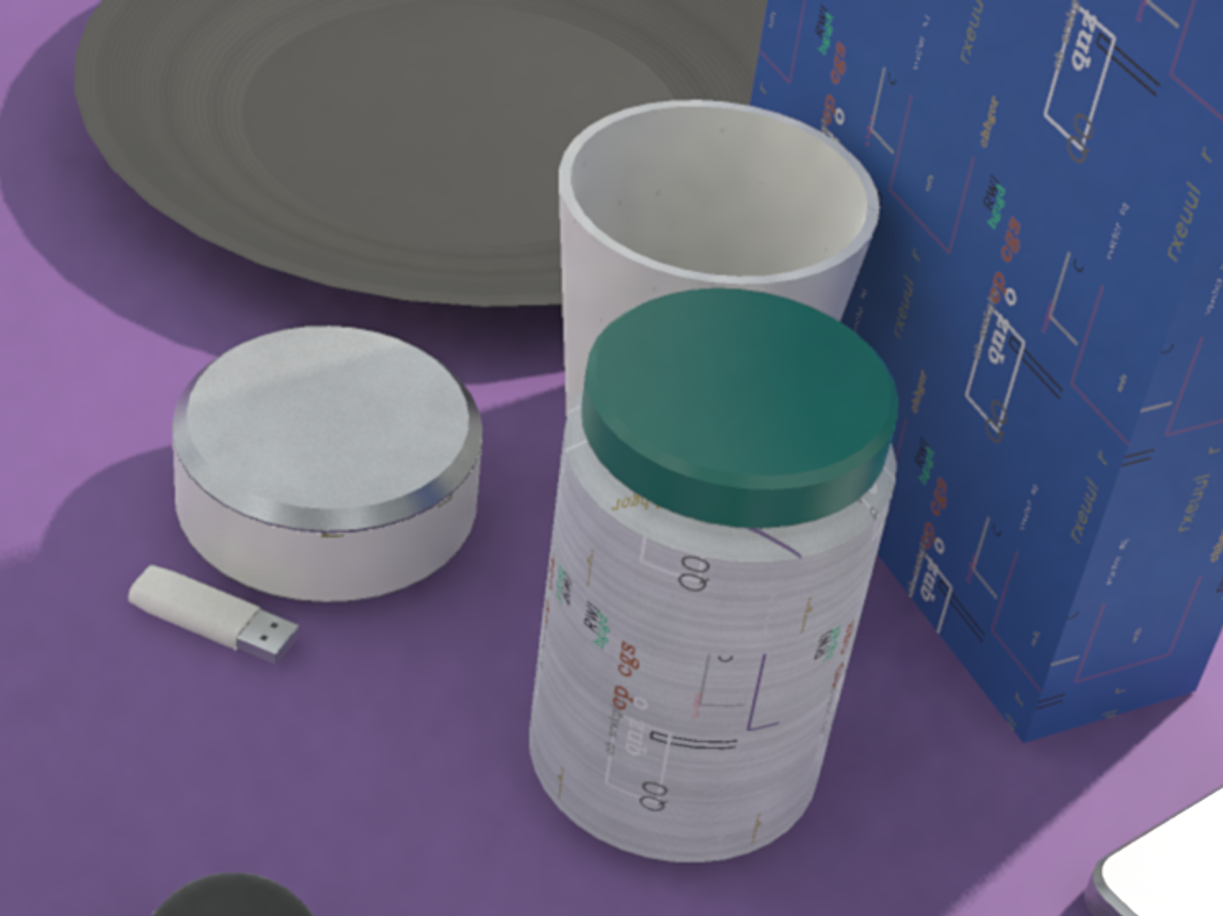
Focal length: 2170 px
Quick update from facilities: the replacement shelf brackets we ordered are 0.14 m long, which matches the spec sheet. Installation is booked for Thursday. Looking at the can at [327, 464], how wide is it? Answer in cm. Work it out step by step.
Depth ≈ 58.4 cm
Edges: (174, 464), (479, 464)
Span in pixels = 479 - 174 = 305 px
True span = depth * span in pixels / focal length = 58.4 * 305 / 2170 = 8.2 cm
